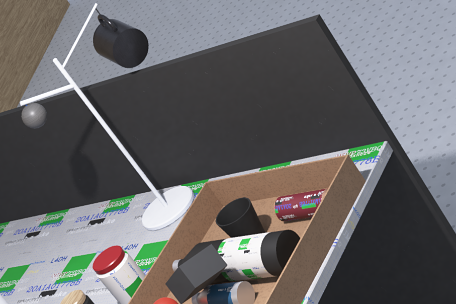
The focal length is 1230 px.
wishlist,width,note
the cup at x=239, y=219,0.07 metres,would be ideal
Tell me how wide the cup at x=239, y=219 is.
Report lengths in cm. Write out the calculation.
Depth ≈ 255.3 cm
Edge pixels: (222, 229), (256, 213)
Size in the image = √((256 - 222)² + (229 - 213)²) = 38 px
Real size = depth · size in the image / focal length = 255.3 · 38 / 1230 = 7.9 cm
